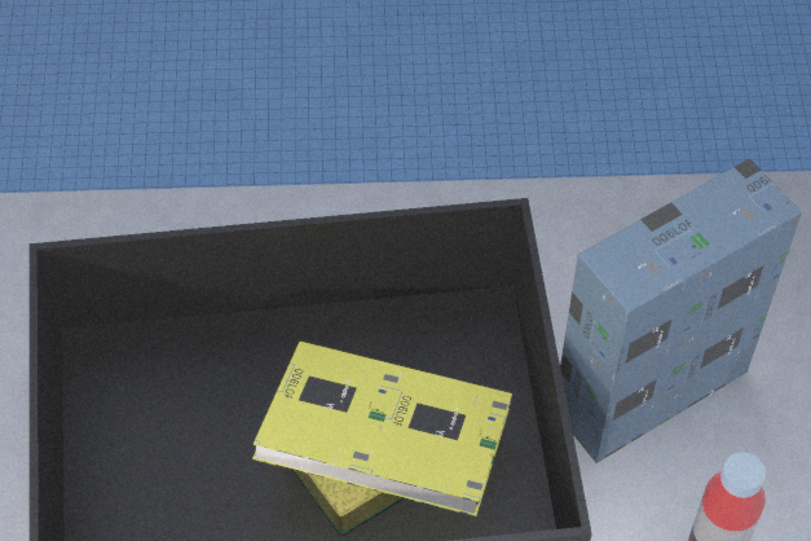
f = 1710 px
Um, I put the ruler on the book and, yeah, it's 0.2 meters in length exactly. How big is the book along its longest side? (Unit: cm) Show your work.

Physical span ≈ 20.0 cm (as stated)
So the length is 20.0 cm.
